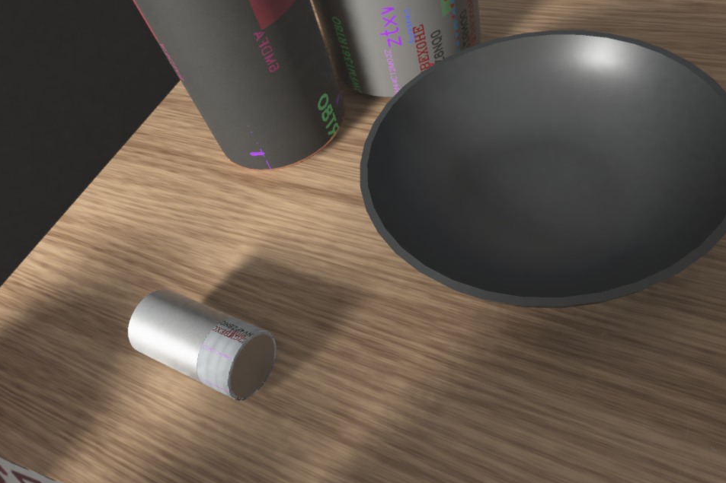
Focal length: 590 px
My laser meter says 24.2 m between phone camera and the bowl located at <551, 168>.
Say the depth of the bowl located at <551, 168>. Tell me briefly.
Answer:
That 24.2 m doesn't fit this picture. I'd estimate 24.2 cm.
